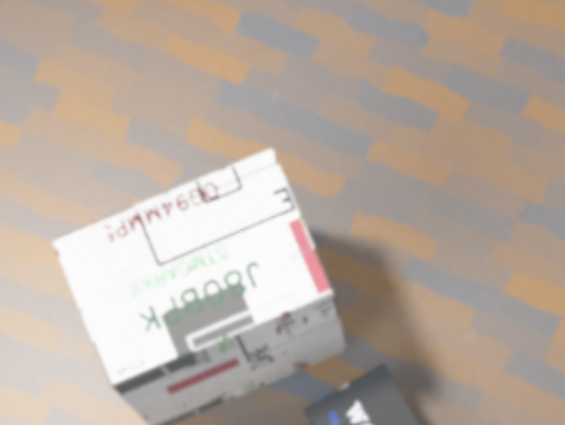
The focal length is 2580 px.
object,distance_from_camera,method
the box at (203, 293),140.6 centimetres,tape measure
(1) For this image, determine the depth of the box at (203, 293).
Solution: 140.6 centimetres
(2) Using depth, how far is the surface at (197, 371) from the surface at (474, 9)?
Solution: approx. 33.8 centimetres
